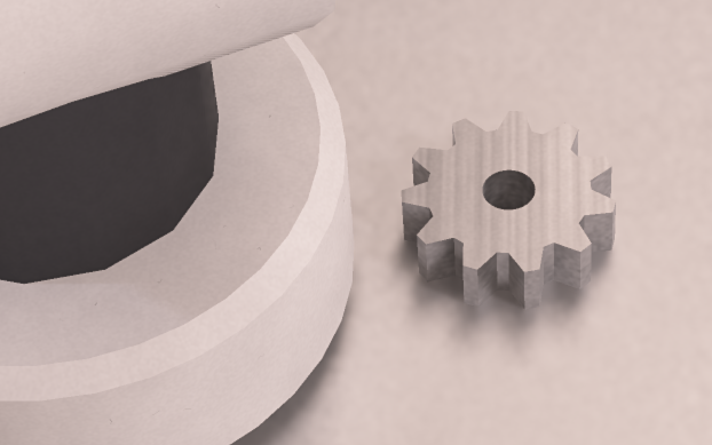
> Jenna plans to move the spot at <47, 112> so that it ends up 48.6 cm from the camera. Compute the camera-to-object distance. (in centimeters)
41.5 centimeters
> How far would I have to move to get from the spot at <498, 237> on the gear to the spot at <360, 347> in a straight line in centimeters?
3.1 centimeters
